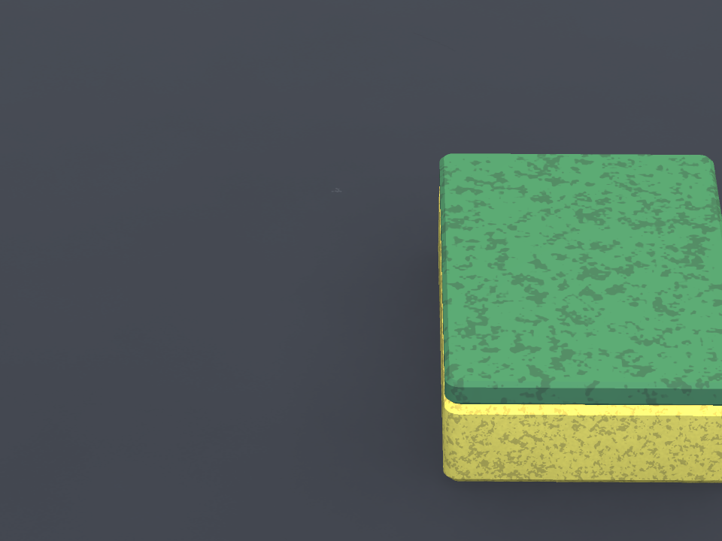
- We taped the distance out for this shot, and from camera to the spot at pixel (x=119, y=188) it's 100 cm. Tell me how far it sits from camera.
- 100 cm from the camera.
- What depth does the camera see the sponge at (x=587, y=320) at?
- Depth: 88.7 cm.
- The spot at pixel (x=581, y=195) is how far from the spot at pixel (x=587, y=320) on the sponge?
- It comes to 6 cm.
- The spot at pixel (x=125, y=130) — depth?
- 102.8 cm.
